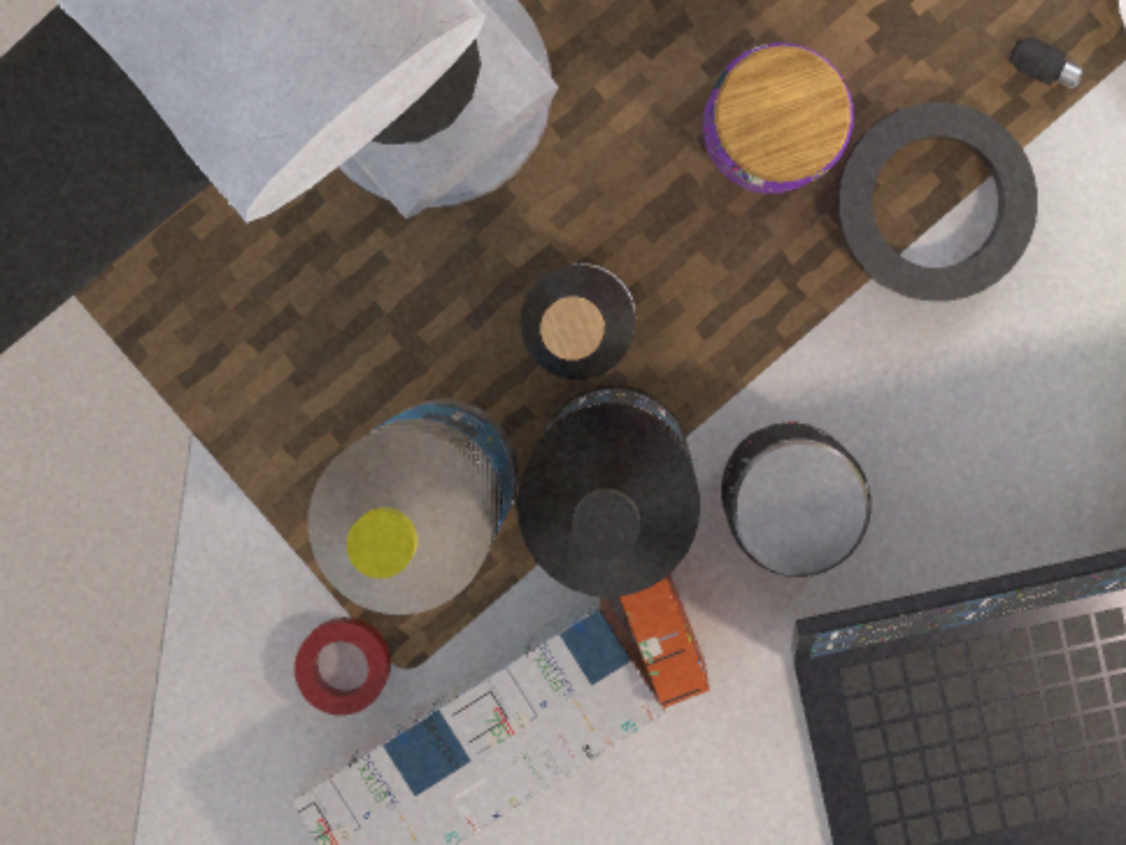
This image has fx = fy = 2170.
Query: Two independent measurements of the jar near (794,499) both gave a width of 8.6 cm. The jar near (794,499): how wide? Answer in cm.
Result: 8.6 cm wide.
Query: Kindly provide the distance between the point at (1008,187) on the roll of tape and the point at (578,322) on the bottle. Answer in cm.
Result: It comes to 32.5 cm.
